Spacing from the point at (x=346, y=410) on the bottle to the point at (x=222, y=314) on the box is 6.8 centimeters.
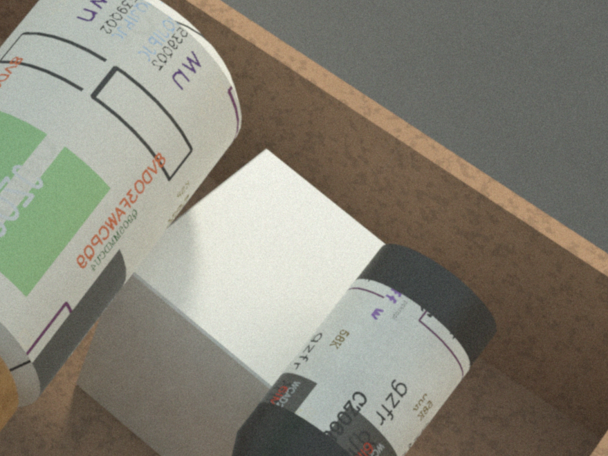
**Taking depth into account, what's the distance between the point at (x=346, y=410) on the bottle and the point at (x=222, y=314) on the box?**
6.8 centimeters

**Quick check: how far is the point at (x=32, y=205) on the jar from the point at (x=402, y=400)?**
12.8 centimeters

